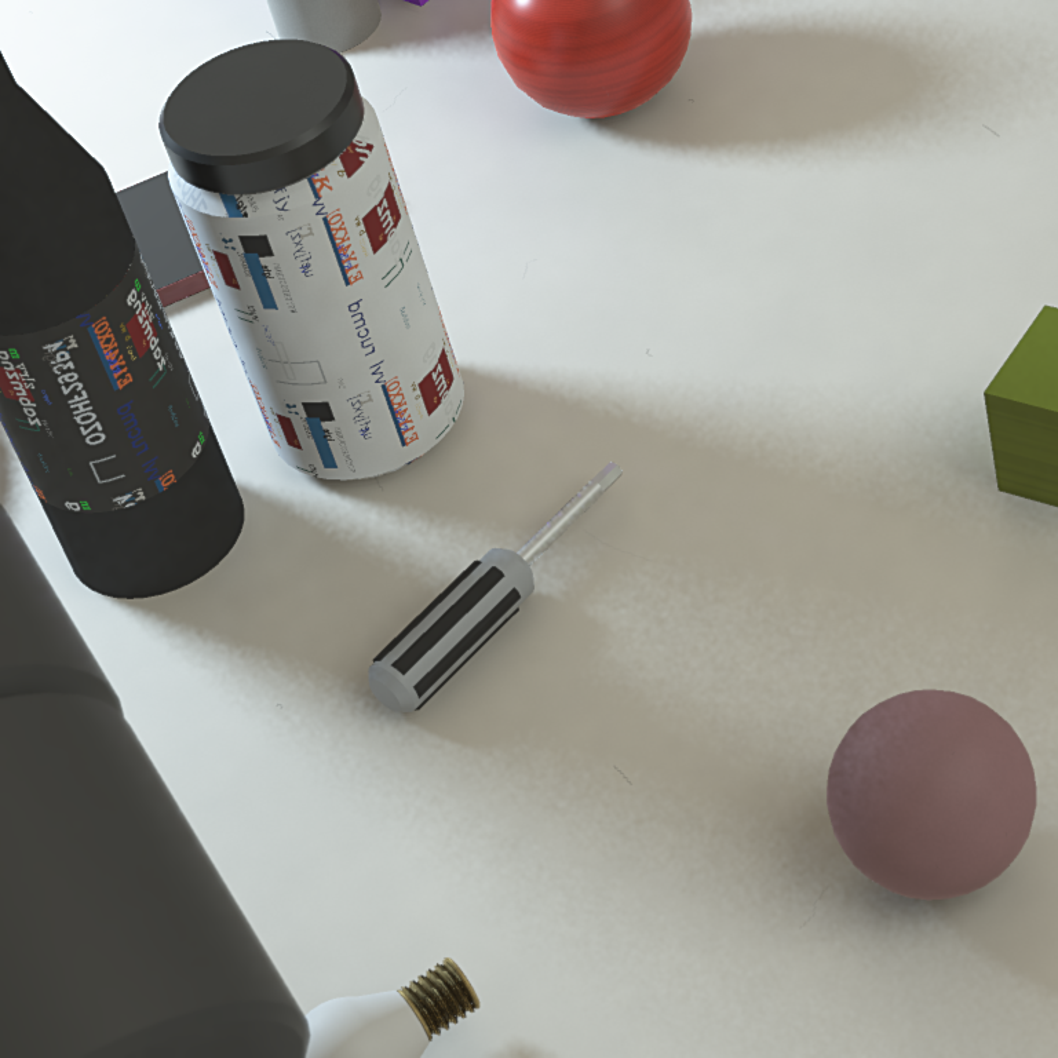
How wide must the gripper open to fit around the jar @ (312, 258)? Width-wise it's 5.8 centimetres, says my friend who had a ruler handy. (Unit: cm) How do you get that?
True size = 5.8 cm (as stated)
There's nothing to calculate: the width is 5.8 cm.
